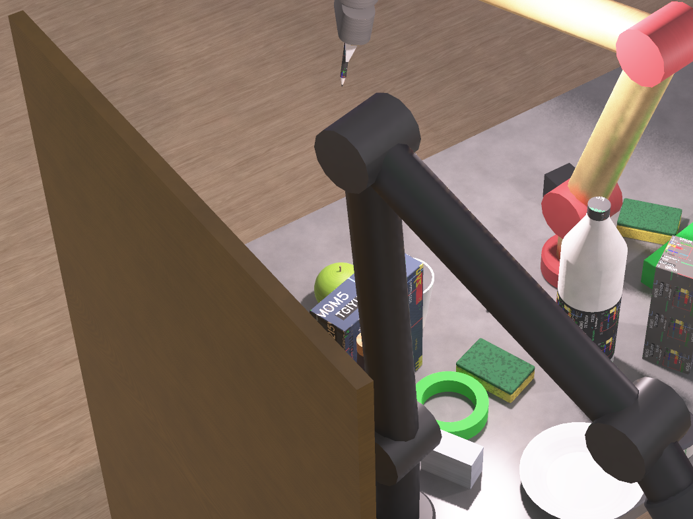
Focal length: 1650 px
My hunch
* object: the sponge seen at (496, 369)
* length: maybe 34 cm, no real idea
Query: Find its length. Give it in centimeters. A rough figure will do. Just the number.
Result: 10
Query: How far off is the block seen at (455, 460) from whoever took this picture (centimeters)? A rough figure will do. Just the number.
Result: 217
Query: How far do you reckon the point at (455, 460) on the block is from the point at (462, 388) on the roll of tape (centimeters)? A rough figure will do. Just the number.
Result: 16
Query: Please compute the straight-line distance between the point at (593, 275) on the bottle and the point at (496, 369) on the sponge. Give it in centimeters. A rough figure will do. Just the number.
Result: 23
